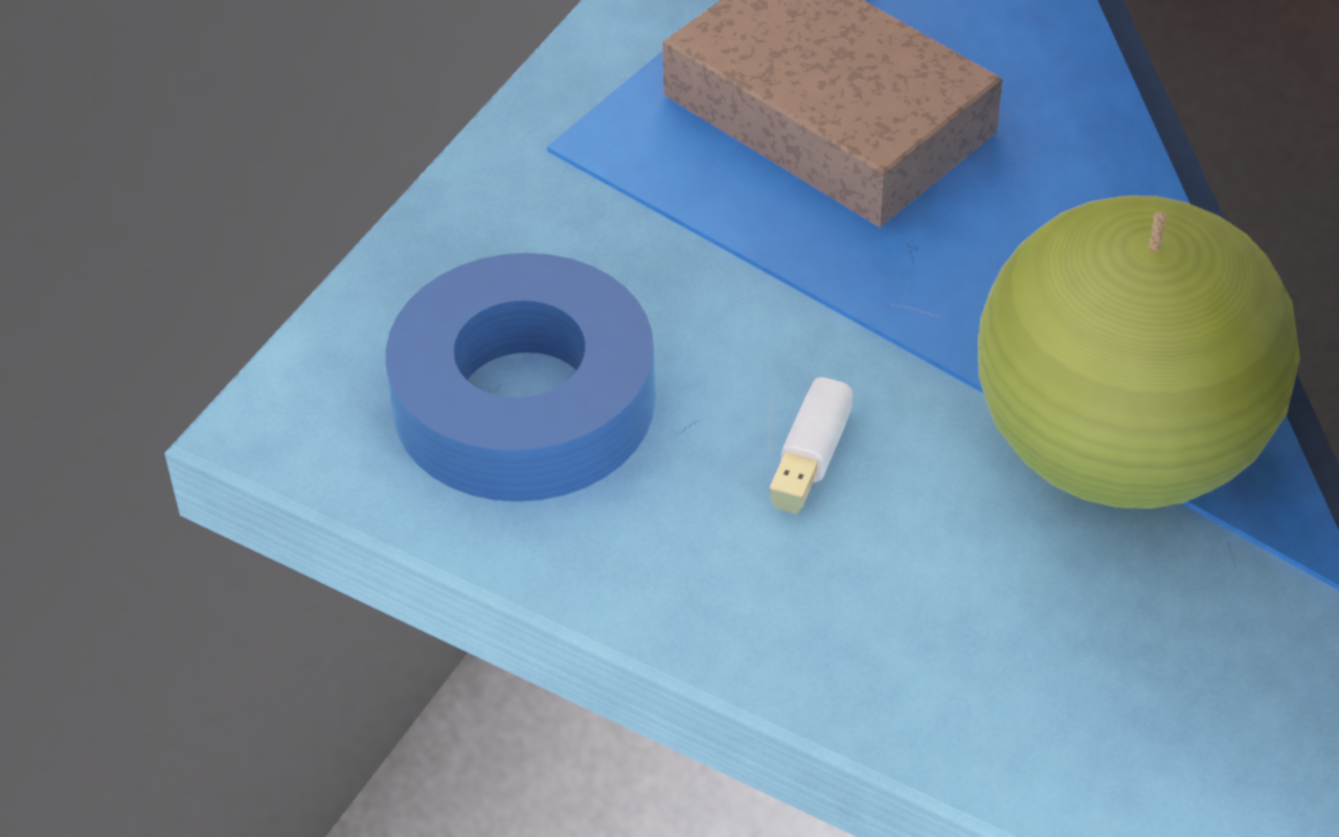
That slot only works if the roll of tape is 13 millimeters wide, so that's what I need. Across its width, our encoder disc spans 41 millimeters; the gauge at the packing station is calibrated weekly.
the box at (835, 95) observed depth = 684 millimeters
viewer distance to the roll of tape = 614 millimeters
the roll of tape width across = 64 millimeters
